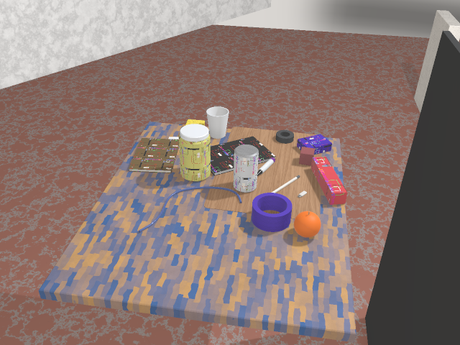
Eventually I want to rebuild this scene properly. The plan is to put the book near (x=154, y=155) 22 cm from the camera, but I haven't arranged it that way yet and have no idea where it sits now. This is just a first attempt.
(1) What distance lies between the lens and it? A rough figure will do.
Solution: about 143 cm
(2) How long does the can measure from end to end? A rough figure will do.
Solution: about 13 cm
